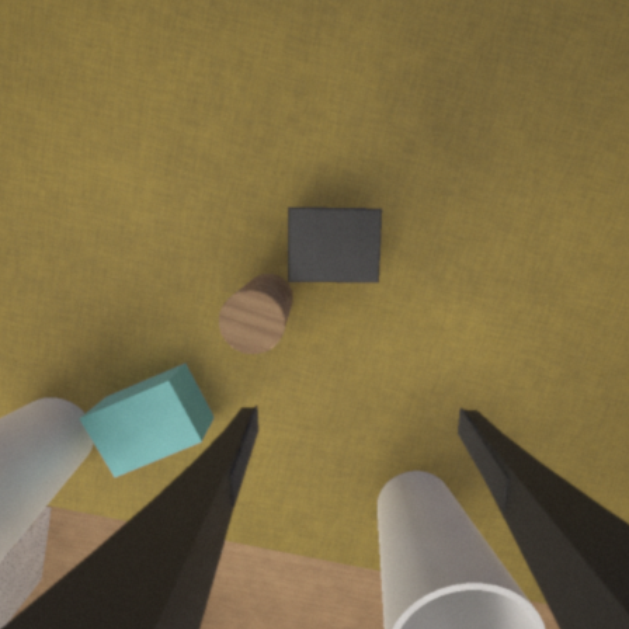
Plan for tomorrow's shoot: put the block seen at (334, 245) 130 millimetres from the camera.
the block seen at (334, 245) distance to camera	158 millimetres
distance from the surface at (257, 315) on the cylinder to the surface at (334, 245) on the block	47 millimetres
